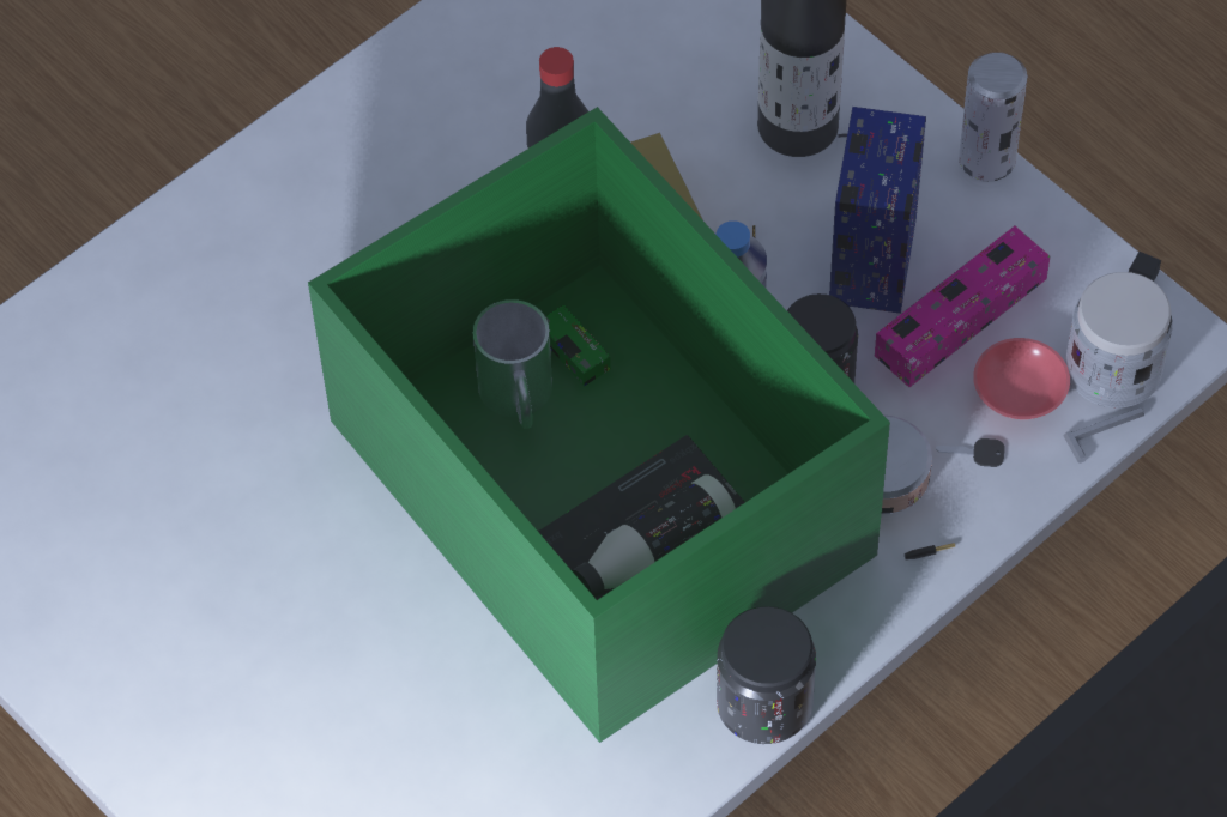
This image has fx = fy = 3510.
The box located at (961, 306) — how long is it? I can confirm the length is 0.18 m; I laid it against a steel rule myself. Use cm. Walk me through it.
Actual span ≈ 18.0 cm (given)
There's nothing to calculate: the length is 18.0 cm.
